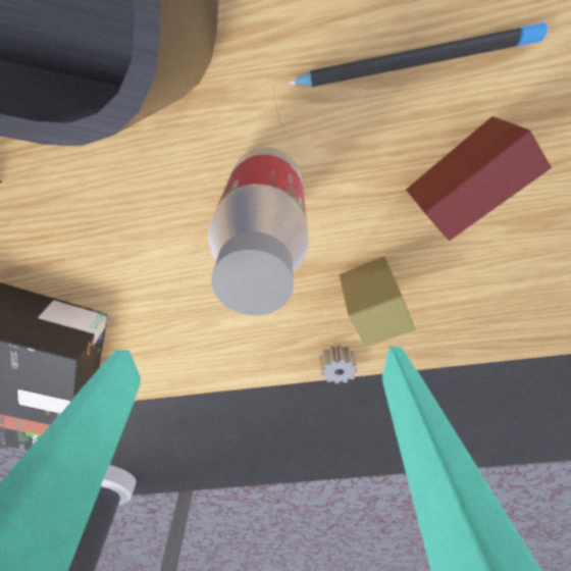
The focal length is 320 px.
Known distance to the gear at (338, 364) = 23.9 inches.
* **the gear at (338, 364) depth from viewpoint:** 23.9 inches
